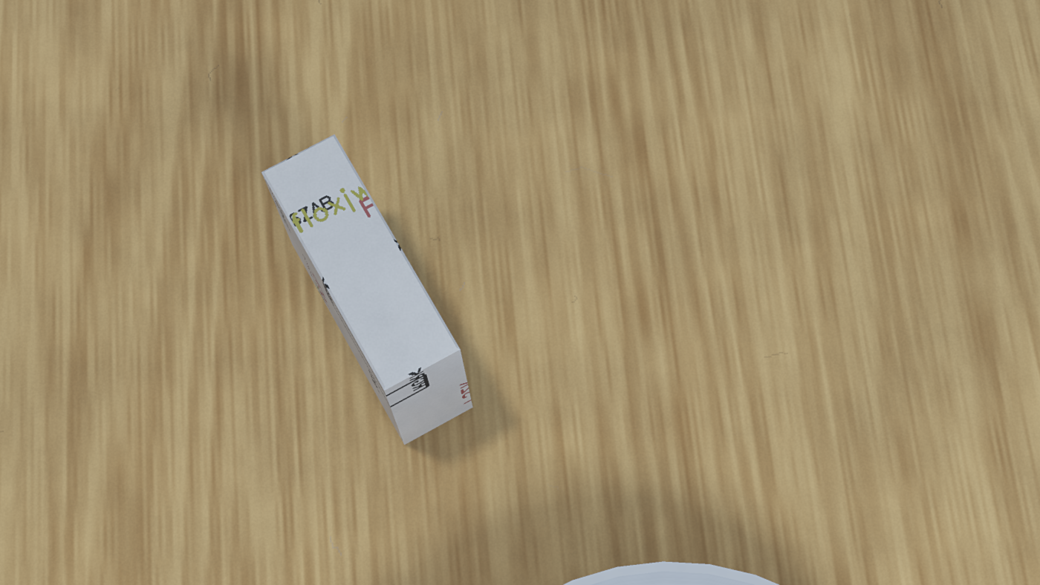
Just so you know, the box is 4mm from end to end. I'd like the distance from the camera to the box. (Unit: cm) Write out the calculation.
4mm can't be right, so I'll go by the picture.
Actual size: about 10.6 cm
Endpoints: (296, 155), (445, 421)
Size in pixels = sqrt((445 - 296)^2 + (421 - 155)^2) = 305 px
Focal length: about 1750 px
Distance = focal length * actual size / size in pixels = 1750 * 10.6 / 305 = 60.8 cm
